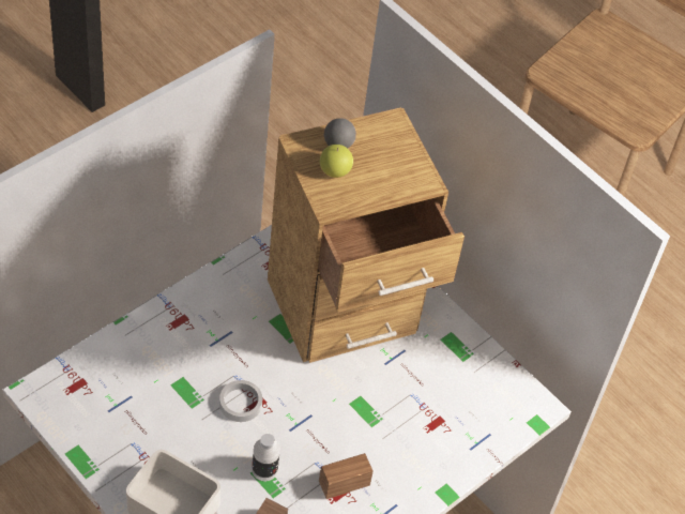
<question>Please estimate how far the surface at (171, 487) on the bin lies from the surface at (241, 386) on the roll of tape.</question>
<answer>29 cm</answer>
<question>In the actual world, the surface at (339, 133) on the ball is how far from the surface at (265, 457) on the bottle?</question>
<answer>69 cm</answer>
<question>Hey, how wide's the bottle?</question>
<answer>5 cm</answer>
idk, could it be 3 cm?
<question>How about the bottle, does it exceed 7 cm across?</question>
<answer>no</answer>
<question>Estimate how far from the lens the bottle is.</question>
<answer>319 cm</answer>
